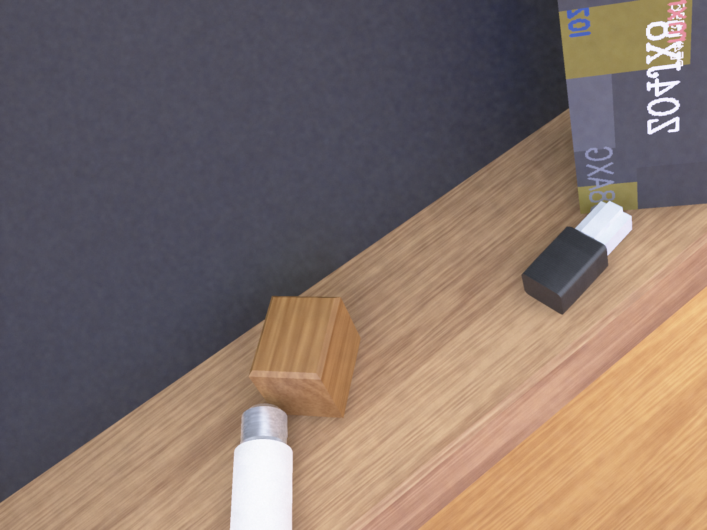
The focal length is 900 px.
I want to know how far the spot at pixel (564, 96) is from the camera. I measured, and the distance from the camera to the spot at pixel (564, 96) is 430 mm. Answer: That's 430 mm.
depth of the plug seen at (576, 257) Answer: 366 mm from the camera.
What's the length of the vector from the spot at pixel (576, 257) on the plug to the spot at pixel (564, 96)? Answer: 101 mm
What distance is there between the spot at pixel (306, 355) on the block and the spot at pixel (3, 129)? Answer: Straight line: 137 mm.
